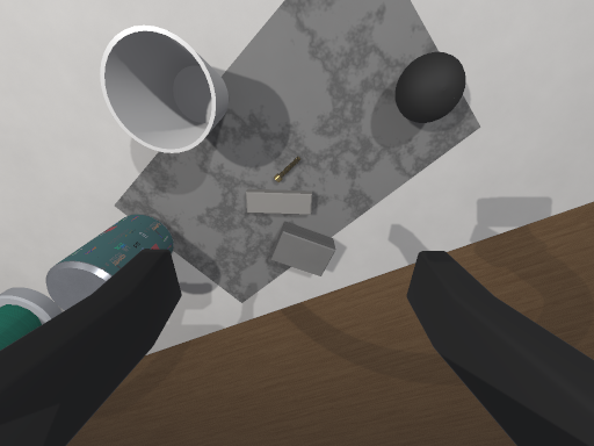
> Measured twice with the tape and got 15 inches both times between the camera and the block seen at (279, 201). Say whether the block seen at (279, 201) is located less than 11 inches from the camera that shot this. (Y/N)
N
